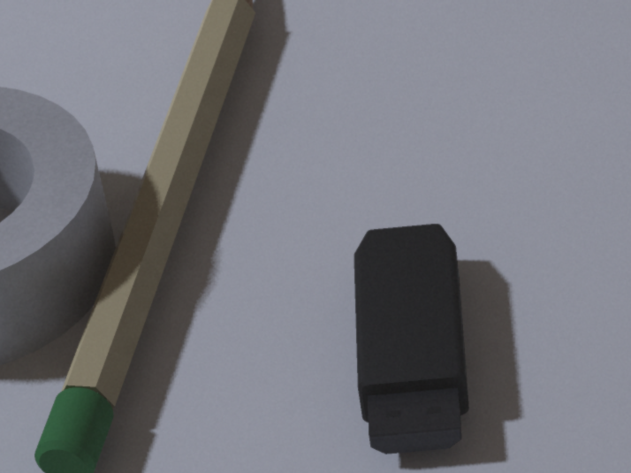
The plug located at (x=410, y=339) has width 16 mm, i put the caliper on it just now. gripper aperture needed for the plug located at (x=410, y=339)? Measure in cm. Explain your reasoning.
Physical size = 1.6 cm (as stated)
Answer: 1.6 cm
